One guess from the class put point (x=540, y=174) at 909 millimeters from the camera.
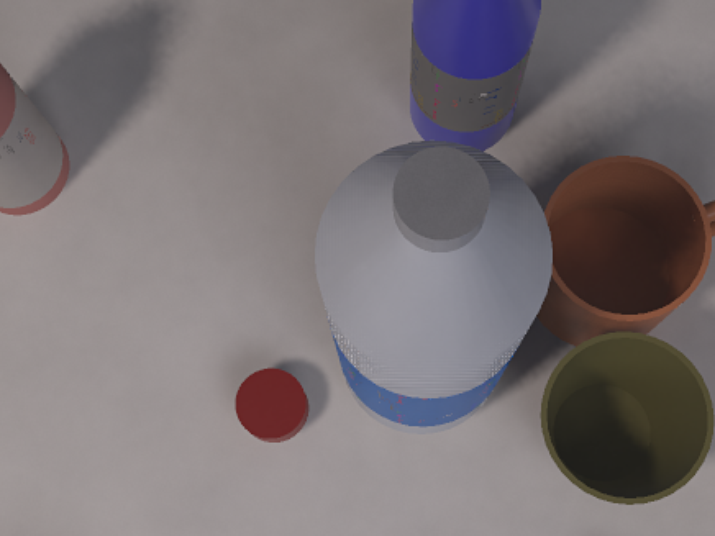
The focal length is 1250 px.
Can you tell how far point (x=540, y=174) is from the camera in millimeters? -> Estimated at 709 millimeters.
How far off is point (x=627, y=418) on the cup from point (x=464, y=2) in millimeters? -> About 253 millimeters apart.
